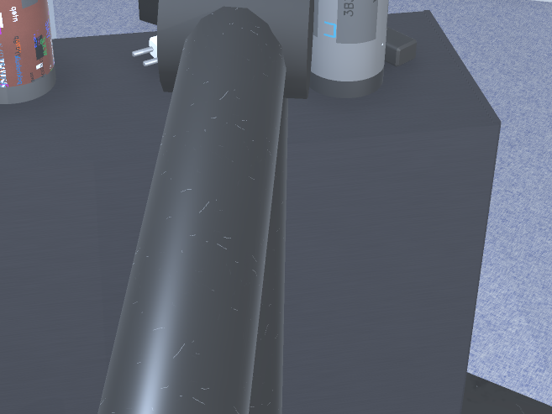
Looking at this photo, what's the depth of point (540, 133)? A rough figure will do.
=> 348 cm
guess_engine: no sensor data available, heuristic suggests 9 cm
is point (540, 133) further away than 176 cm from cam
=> Yes
